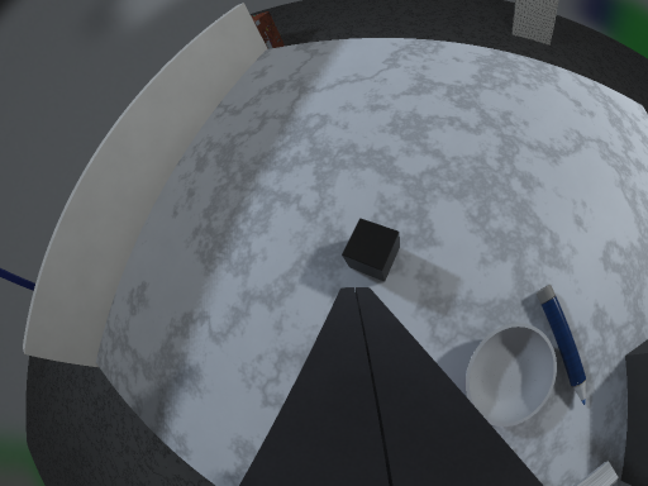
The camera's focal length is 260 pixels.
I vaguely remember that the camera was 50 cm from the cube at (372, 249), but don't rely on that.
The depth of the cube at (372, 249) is 20 cm.
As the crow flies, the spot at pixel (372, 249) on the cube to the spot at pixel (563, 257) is 20 cm.
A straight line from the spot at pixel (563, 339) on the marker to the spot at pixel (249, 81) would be 61 cm long.
